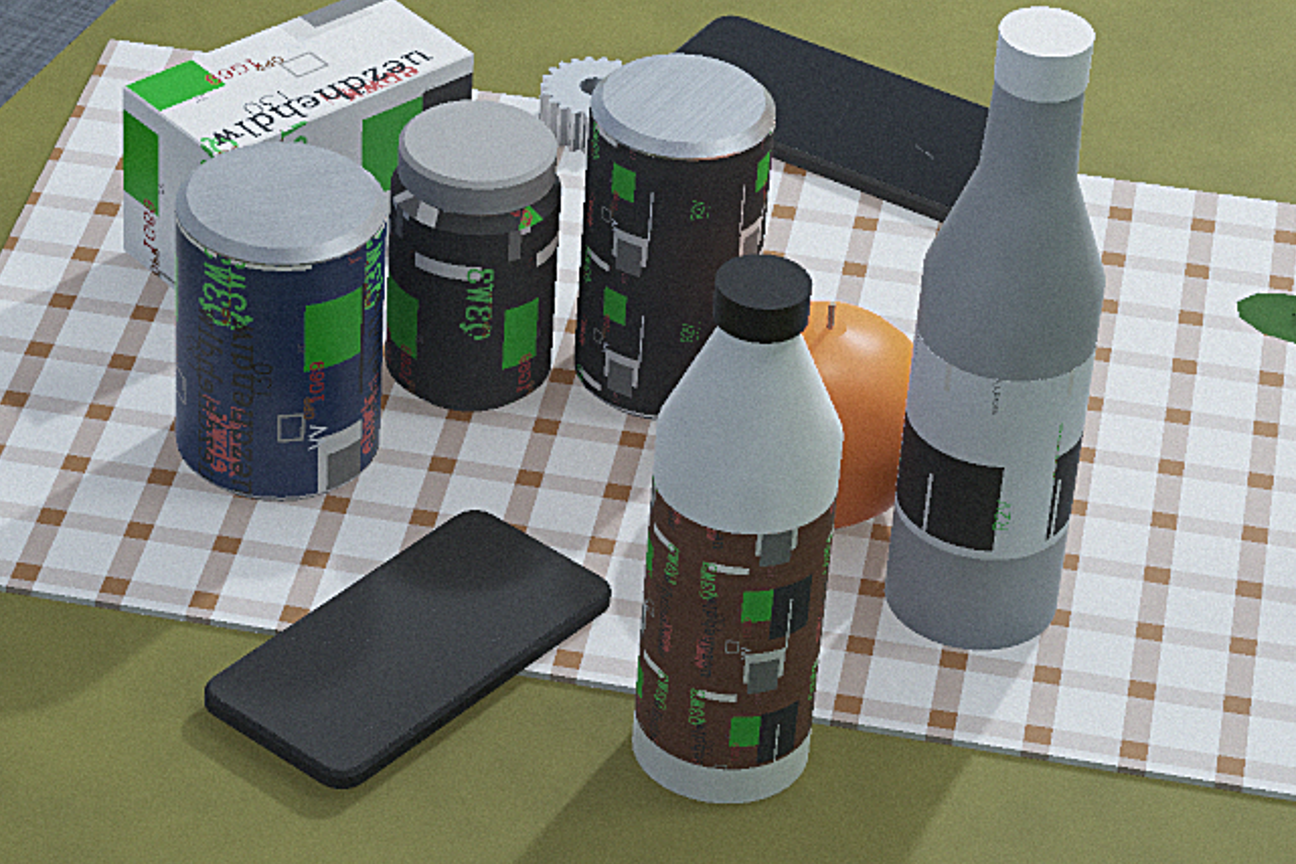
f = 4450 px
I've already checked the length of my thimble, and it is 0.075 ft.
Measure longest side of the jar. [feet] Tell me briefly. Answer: Probably 0.4 ft.
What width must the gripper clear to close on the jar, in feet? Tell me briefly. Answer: 0.2 ft or so.
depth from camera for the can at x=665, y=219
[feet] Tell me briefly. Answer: About 5.2 ft.
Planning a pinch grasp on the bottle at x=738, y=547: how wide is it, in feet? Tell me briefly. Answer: Around 0.2 ft, I'd say.
